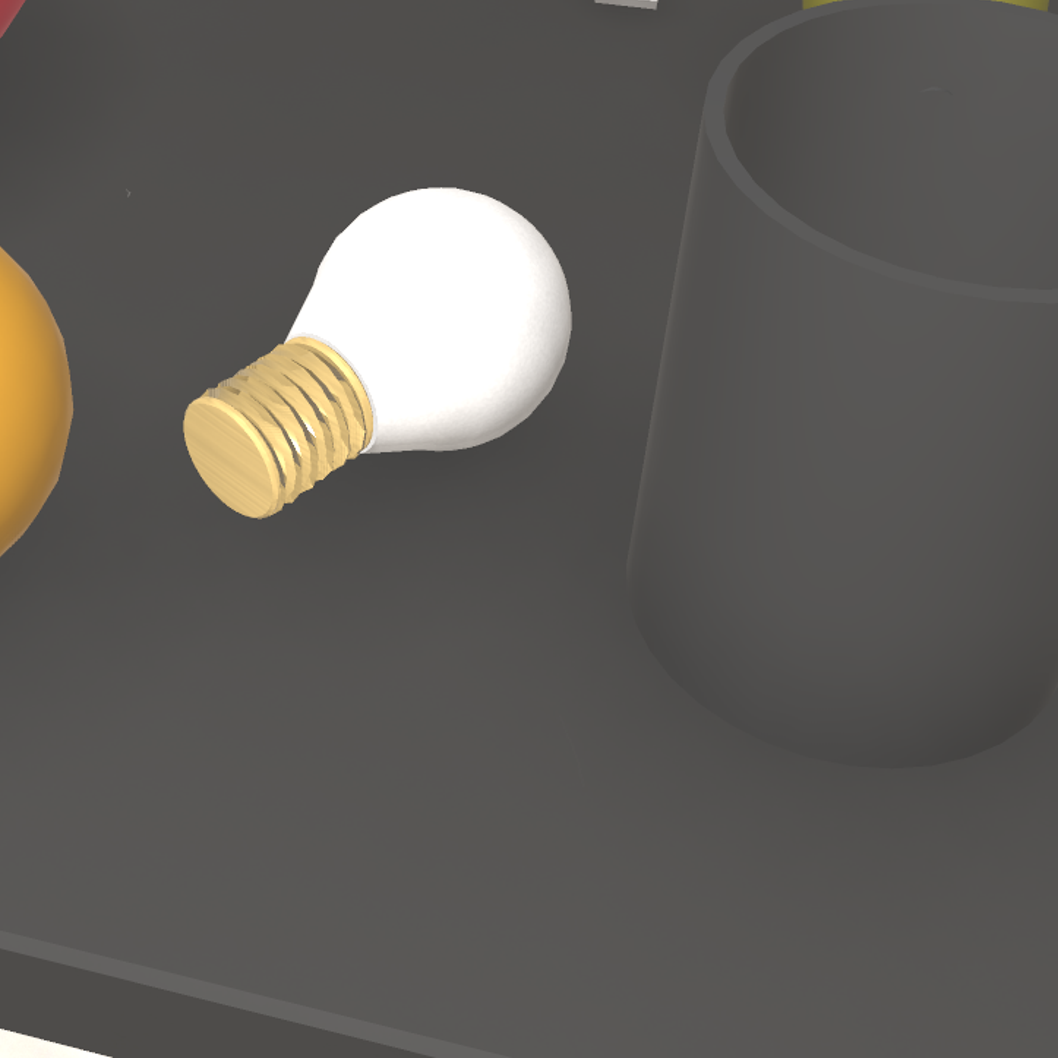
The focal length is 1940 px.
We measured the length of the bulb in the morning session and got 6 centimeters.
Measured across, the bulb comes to 3 centimeters.
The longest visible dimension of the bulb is 6 centimeters.
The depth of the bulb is 28 centimeters.
